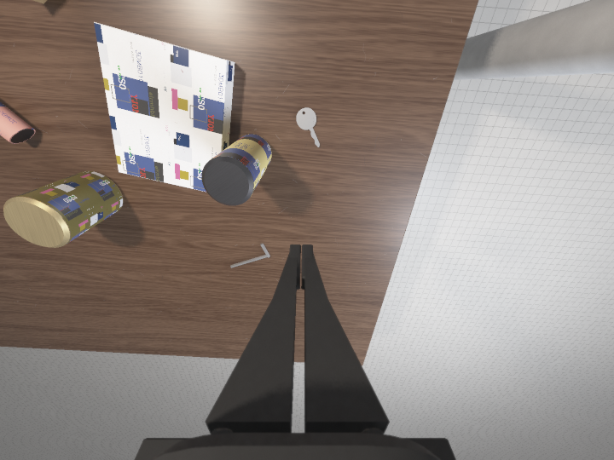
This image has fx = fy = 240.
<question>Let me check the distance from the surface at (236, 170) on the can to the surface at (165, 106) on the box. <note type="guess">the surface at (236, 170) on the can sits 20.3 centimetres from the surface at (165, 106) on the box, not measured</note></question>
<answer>15.6 centimetres</answer>
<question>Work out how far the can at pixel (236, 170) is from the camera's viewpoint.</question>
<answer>23.5 centimetres</answer>
